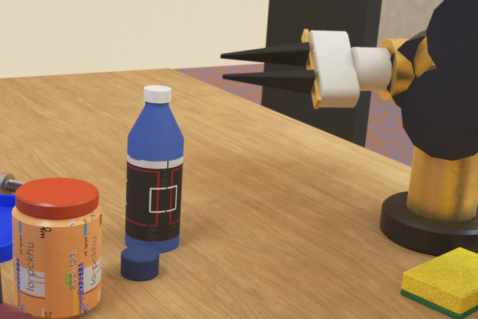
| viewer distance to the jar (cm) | 72.7 |
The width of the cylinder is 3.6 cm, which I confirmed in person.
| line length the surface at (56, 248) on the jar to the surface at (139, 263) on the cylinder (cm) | 11.6 |
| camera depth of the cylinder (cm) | 76.4 |
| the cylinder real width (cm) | 3.6 |
